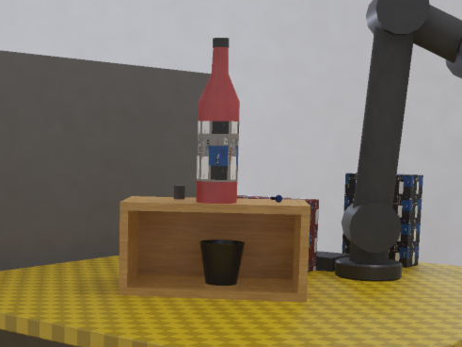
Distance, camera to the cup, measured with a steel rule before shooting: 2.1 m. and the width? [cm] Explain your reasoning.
Distance from the camera ≈ 210.0 cm (as stated)
Endpoints: (202, 262), (240, 262)
Apparent size = 240 − 202 = 38 px
Focal length ≈ 880 px
Real size = distance from the camera × apparent size / focal length = 210.0 × 38 / 880 = 9.1 cm
